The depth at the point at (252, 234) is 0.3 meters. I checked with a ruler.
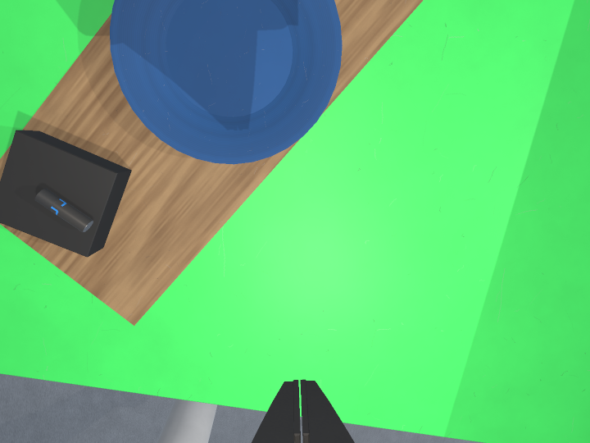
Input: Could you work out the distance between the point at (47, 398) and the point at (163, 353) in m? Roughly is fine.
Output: I get 0.95 meters.
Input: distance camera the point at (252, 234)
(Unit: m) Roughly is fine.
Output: I'll go with the given 0.3 meters.
